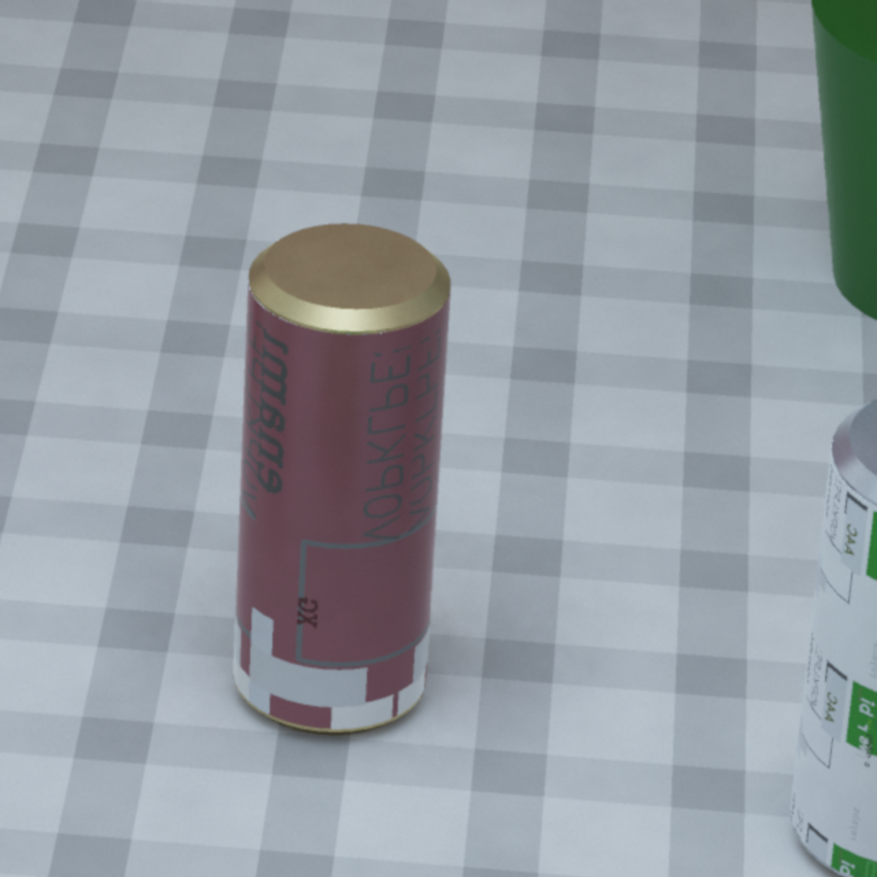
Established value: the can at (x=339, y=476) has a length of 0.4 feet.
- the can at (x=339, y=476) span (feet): 0.4
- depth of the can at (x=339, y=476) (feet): 3.7
